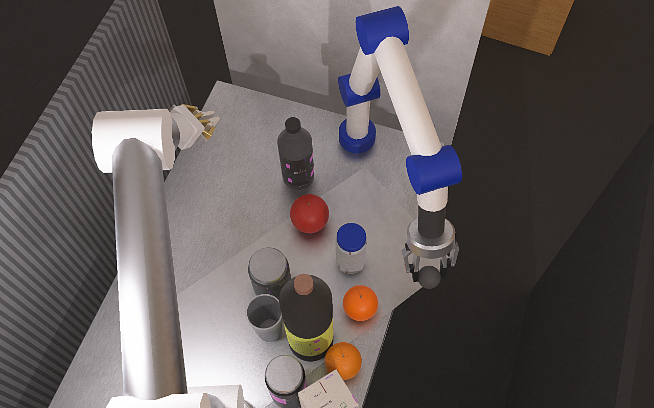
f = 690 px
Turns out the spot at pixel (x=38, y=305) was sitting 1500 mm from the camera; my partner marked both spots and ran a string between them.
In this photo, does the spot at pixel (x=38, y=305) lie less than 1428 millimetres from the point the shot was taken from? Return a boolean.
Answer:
False
